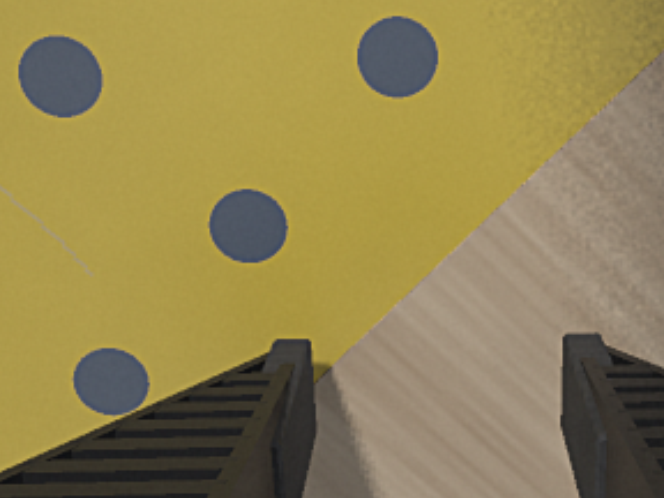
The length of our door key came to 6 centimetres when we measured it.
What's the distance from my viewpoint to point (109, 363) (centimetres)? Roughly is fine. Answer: Estimated at 15 centimetres.
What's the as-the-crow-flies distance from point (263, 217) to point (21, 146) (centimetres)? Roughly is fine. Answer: Somewhere around 4 centimetres.
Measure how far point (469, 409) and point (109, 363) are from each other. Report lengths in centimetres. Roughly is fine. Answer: Straight line: 6 centimetres.
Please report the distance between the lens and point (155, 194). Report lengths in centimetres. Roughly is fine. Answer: It's roughly 14 centimetres from the lens.
